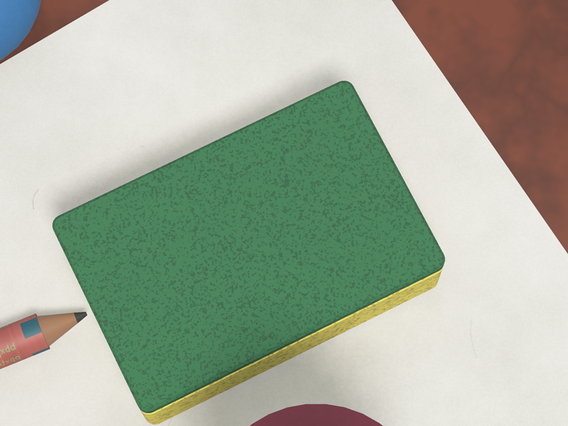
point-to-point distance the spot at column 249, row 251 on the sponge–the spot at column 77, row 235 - 5.8 cm
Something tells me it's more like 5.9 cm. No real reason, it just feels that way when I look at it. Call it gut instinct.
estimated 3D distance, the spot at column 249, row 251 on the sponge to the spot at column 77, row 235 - 5.8 cm
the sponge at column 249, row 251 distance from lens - 58.7 cm
